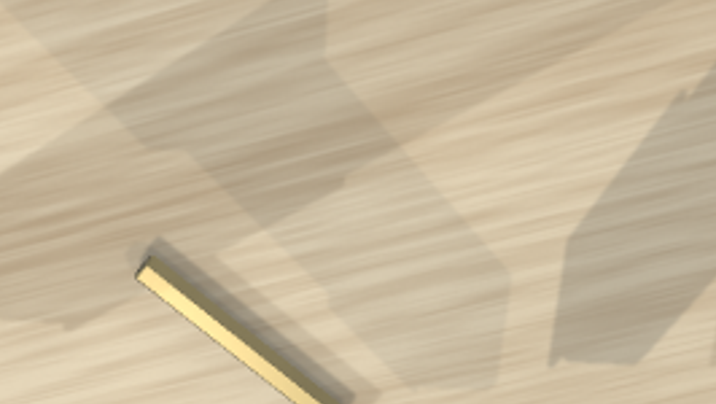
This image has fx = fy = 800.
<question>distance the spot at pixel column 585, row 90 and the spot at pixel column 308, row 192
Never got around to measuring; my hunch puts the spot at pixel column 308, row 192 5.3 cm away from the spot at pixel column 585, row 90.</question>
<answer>Estimated: 4.2 cm.</answer>
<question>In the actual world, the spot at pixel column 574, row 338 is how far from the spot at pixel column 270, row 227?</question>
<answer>About 5.1 cm, straight-line.</answer>
